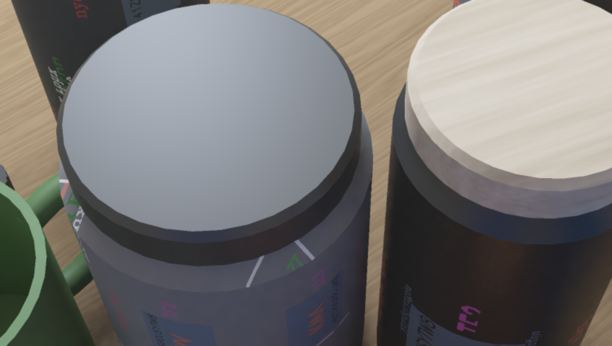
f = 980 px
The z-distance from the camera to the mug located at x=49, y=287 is 28.3 cm.
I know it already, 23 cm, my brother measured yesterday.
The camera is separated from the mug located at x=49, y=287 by 23 cm.
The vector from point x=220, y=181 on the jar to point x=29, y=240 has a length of 8.3 cm.
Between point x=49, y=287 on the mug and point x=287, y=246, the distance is 6.5 cm.
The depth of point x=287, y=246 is 20 cm.
